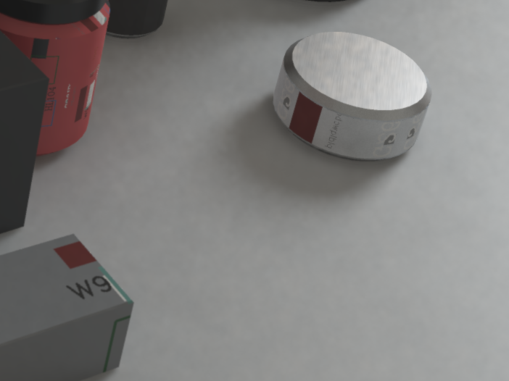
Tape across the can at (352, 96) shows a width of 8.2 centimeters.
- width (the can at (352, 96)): 8.2 centimeters.
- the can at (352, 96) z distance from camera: 82.8 centimeters.
